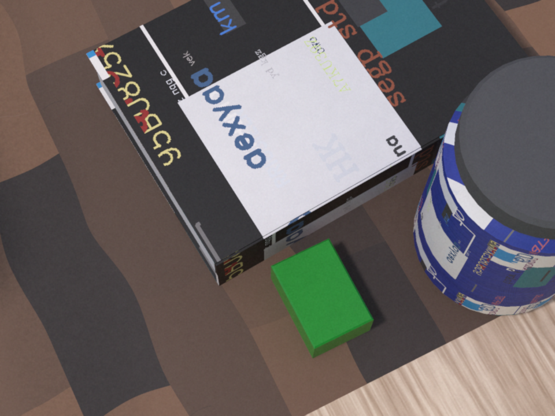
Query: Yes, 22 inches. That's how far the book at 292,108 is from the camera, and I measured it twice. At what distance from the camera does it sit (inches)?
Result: 22 inches
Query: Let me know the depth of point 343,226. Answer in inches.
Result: Around 22.6 inches
